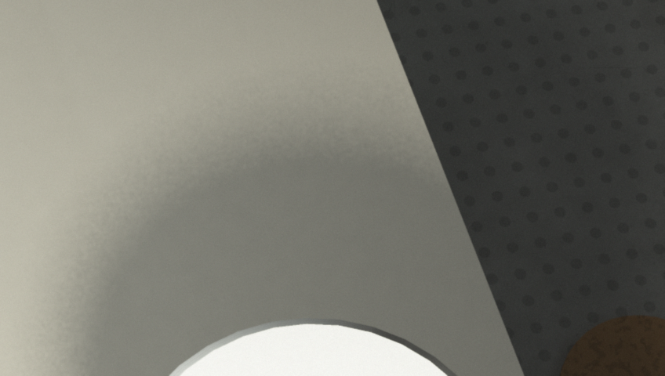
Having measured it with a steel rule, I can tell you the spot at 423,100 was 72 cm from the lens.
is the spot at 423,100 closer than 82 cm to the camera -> yes
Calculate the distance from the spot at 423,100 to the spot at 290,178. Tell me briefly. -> Straight line: 41 cm.
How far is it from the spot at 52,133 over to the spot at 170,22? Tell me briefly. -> 4 cm
